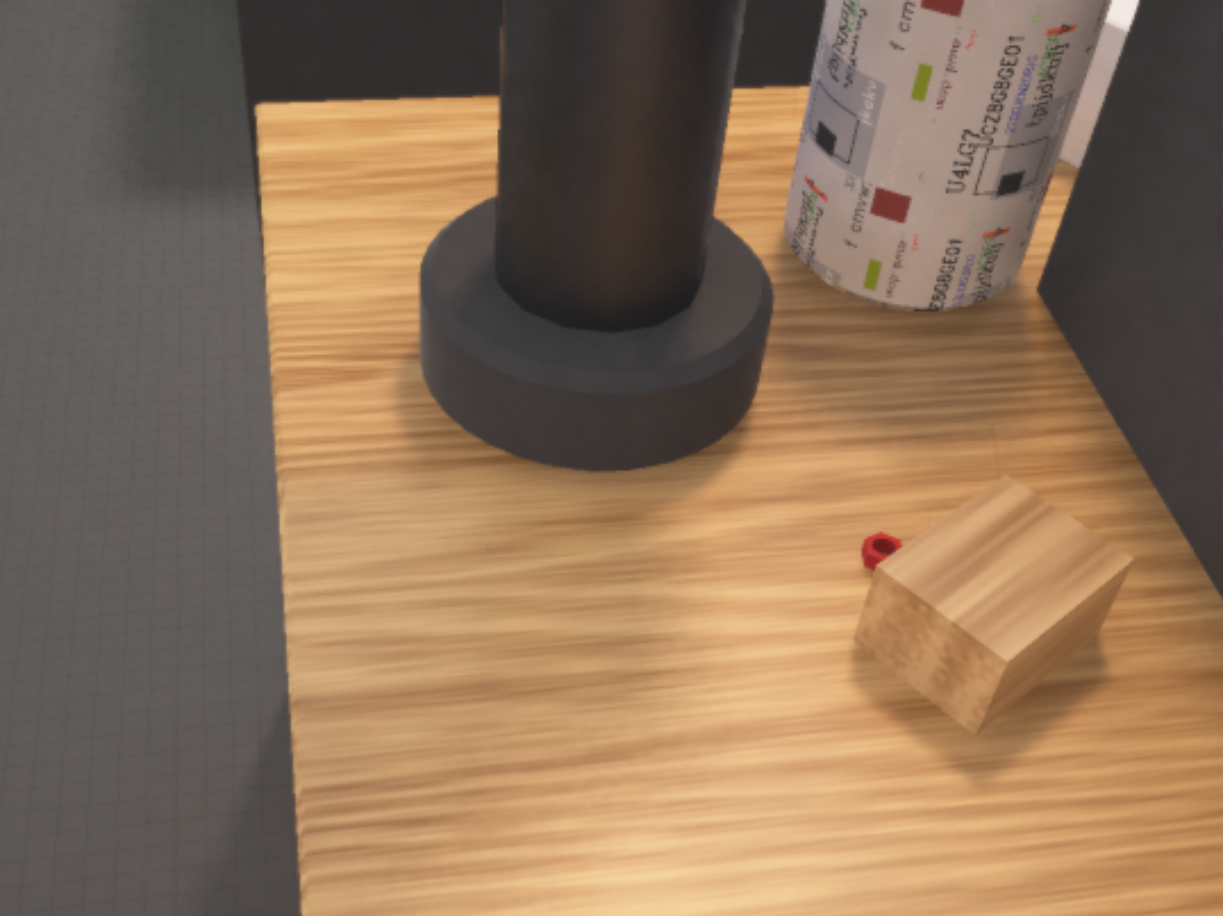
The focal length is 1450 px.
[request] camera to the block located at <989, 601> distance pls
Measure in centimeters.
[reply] 33.8 cm
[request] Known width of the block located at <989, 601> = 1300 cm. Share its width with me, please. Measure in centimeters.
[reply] It looks closer to 4.8 cm, so I'd double-check that 1300 cm.
